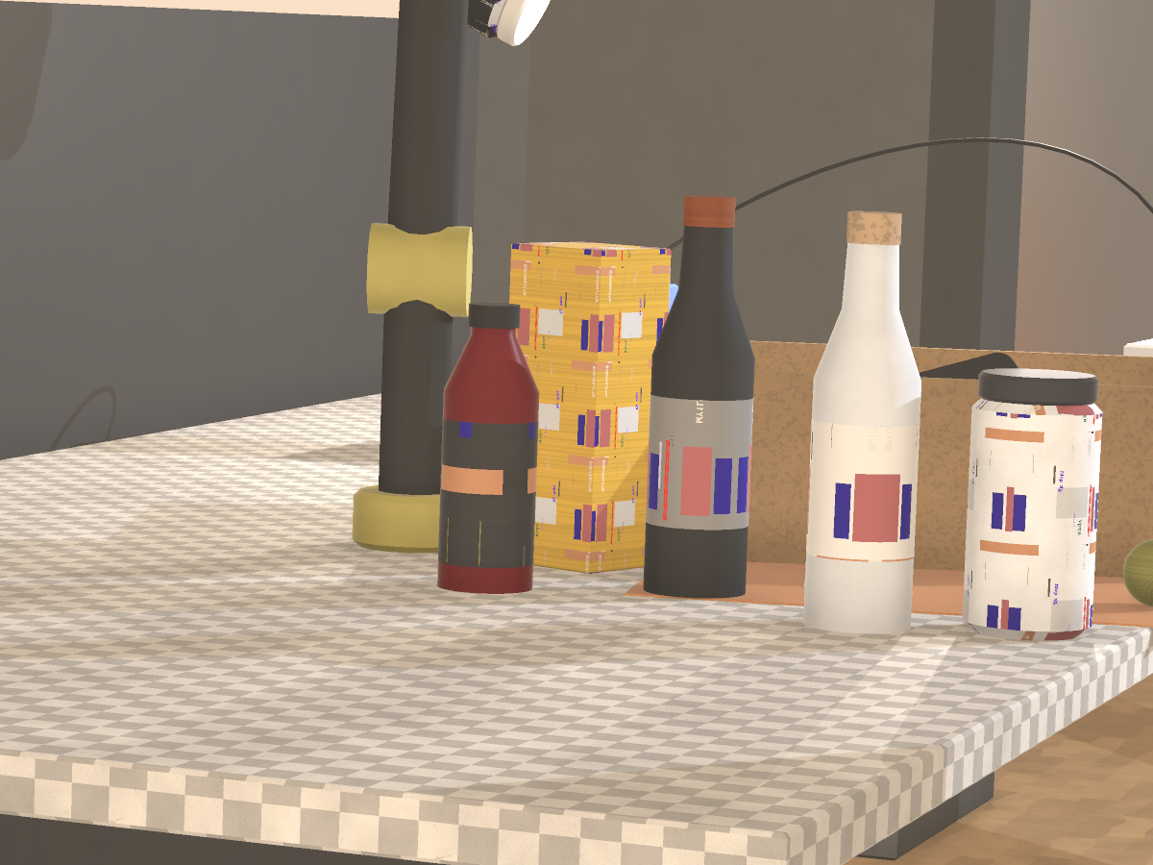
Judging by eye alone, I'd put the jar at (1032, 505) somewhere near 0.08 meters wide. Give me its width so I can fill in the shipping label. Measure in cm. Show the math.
Distance from the camera ≈ 223.8 cm
Opposite edges: (967, 501), (1097, 507)
Span in pixels = sqrt((1097 - 967)^2 + (507 - 501)^2) = 130 px
Focal length ≈ 4050 px
Actual span = distance from the camera * span in pixels / focal length = 223.8 * 130 / 4050 = 7.2 cm
